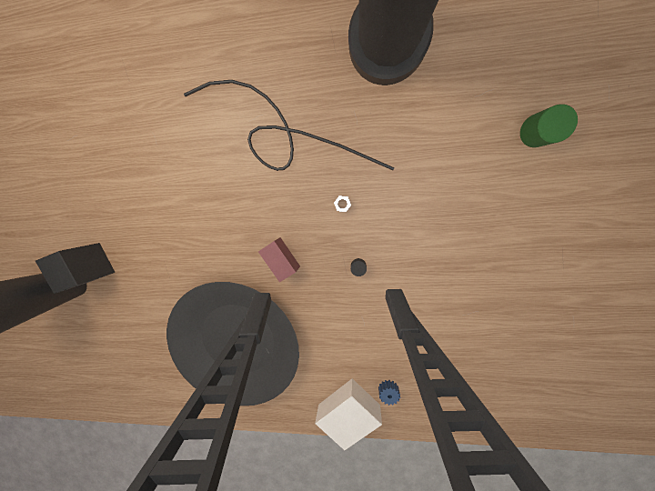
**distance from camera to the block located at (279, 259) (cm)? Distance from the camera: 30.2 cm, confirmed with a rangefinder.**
30.2 cm.

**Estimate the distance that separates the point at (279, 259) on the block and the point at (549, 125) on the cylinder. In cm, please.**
30.6 cm

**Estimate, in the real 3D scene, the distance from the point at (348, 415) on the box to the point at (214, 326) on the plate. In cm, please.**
Straight line: 22.2 cm.

